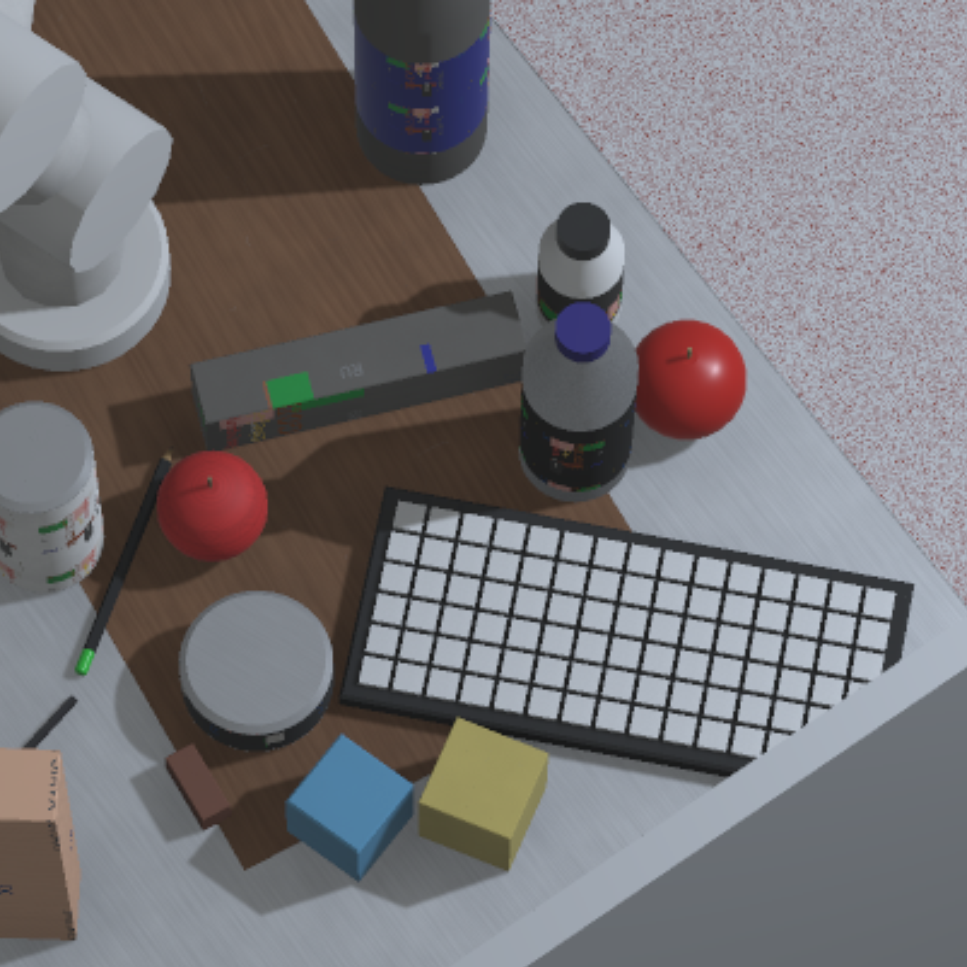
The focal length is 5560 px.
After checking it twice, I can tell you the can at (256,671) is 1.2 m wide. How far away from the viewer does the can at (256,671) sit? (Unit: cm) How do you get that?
1.2 m can't be right, so I'll go by the picture.
Actual size ~ 8.3 cm
Opposite edges: (179, 671), (331, 671)
Size in the image = 331 - 179 = 152 px
Distance = focal length * actual size / size in the image = 5560 * 8.3 / 152 = 303.6 cm
